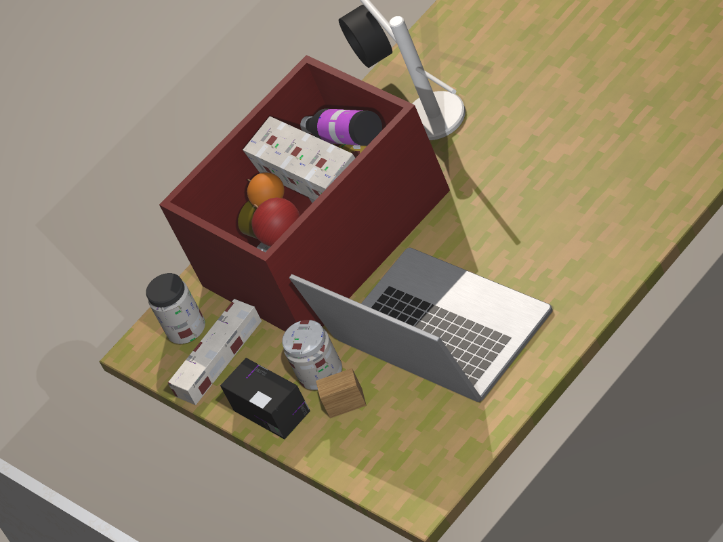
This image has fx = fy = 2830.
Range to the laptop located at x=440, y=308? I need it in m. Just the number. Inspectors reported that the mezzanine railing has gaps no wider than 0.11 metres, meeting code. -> 4.7
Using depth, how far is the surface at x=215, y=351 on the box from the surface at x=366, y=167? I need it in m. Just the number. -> 0.4
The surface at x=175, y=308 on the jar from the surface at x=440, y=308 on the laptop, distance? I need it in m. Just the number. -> 0.45
